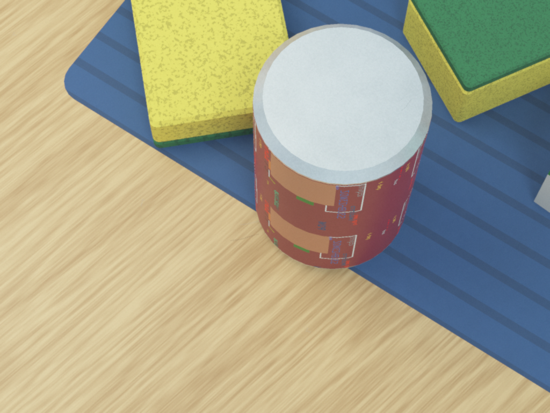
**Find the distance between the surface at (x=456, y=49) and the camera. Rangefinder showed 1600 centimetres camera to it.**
1600 centimetres can't be right. It looks like about 59.4 centimetres.

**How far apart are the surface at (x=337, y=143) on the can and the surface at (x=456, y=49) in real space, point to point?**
12.6 centimetres

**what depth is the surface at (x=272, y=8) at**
61.8 centimetres

